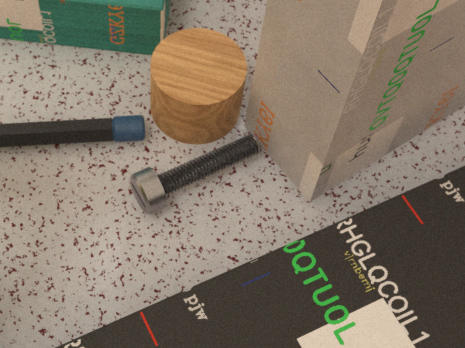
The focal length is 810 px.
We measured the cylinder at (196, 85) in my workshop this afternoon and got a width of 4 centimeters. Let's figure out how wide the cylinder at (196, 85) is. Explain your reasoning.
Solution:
Real size = 4.0 cm (as stated)
No estimate is needed, so the answer is 4.0 cm.
